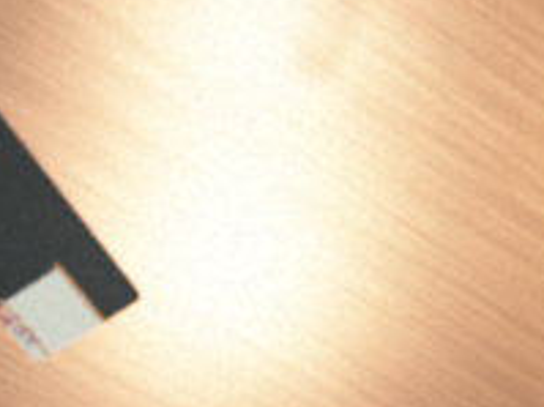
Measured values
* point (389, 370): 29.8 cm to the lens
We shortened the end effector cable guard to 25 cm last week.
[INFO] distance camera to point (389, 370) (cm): 29.8
